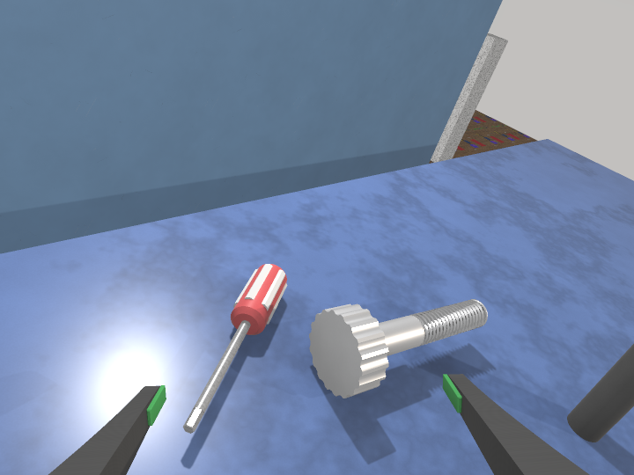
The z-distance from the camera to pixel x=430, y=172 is 23.3in.
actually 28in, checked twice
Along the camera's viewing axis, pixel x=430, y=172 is 28in out.
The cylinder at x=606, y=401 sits 12.9in from the camera.
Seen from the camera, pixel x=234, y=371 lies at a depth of 12.1in.
